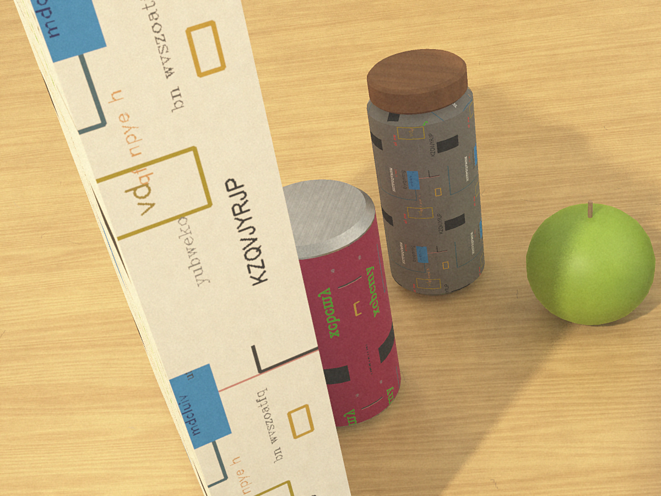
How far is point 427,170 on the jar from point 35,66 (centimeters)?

Approx. 65.3 cm

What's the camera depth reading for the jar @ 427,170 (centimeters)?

Approx. 49.2 cm

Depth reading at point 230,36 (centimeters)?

Approx. 24.2 cm

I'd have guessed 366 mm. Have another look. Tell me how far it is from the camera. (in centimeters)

Approx. 24.2 cm

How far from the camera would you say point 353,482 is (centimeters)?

Approx. 44.3 cm

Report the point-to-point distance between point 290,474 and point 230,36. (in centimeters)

Approx. 17.5 cm

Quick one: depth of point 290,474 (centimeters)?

Approx. 33.7 cm

